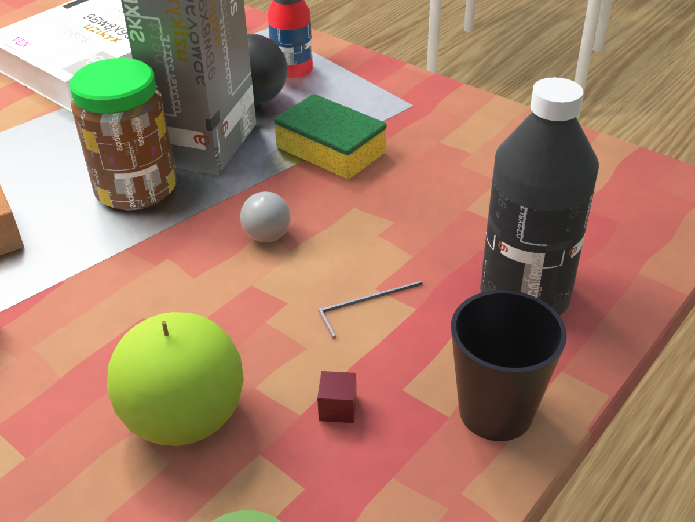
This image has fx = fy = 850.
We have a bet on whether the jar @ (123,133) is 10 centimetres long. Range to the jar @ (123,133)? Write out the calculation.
Actual size ~ 12.1 cm
Edges: (105, 59), (142, 207)
Size in the image = sqrt((142 - 105)**2 + (207 - 59)**2) = 153 px
Depth = focal length * actual size / size in the image = 850 * 12.1 / 153 = 67.2 cm
